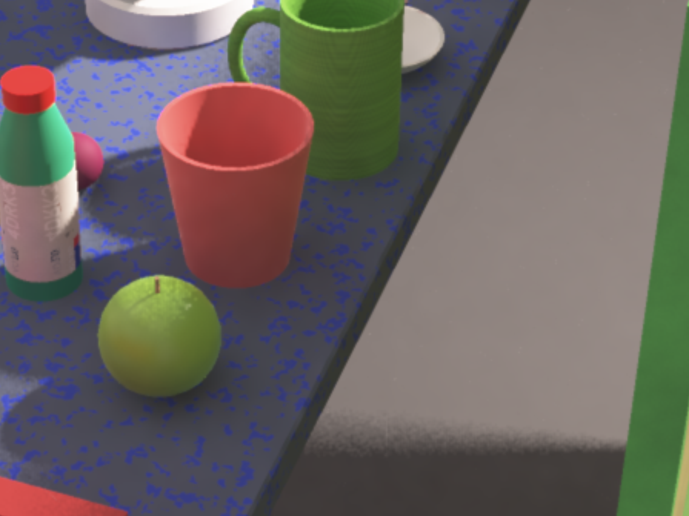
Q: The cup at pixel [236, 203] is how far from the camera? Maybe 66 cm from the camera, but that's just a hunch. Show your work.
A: Actual size ≈ 12.1 cm
Edge pixels: (226, 83), (268, 280)
Size in the image = sqrt((268 - 226)^2 + (280 - 83)^2) = 201 px
Focal length ≈ 1980 px
Depth = focal length * actual size / size in the image = 1980 * 12.1 / 201 = 119.2 cm
